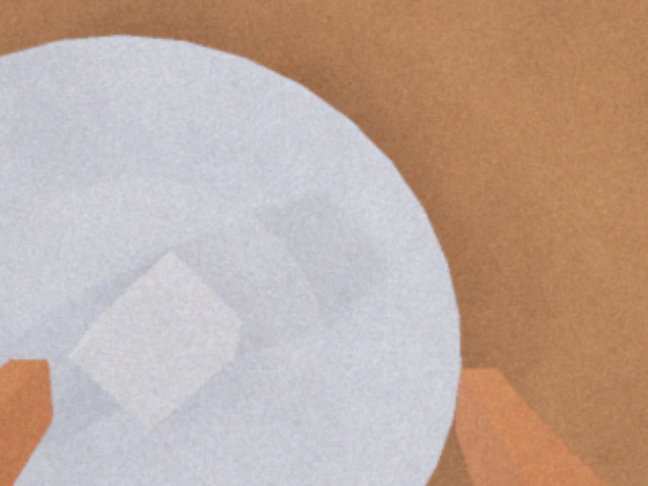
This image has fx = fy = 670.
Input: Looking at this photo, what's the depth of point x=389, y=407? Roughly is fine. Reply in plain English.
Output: About 28 cm from the camera.
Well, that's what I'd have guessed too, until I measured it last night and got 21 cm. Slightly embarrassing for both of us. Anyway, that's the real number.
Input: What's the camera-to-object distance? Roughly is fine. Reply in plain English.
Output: According to the information above, 21 cm.
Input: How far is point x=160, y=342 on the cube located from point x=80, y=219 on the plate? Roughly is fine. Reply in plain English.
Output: Straight line: 5 cm.
